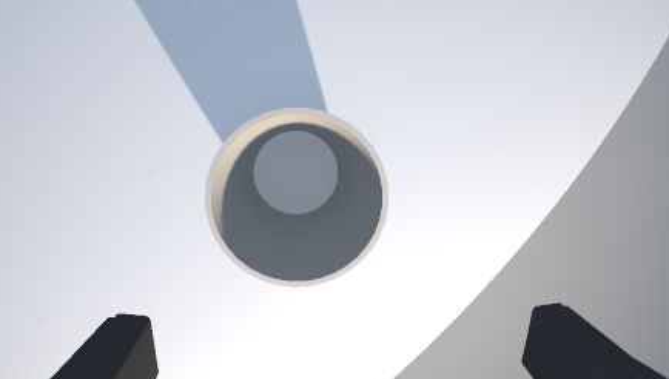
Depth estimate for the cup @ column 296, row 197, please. 29.7 centimeters
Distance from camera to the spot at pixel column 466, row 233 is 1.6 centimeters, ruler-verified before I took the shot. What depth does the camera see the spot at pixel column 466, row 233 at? 1.6 centimeters can't be right. It looks like about 31.7 centimeters.
